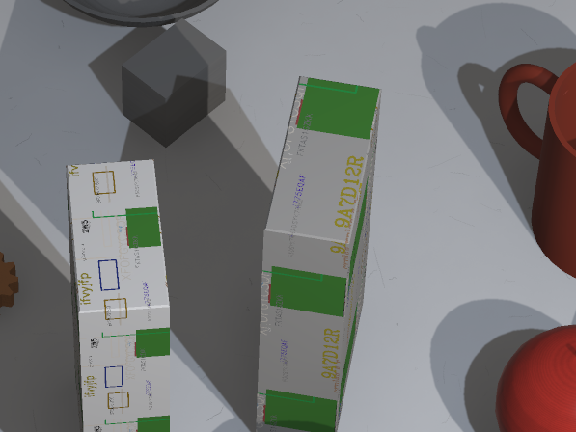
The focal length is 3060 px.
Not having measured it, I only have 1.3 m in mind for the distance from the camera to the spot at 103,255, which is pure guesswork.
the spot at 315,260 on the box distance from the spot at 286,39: 0.3 m
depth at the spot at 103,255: 1.4 m
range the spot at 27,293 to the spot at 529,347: 0.3 m
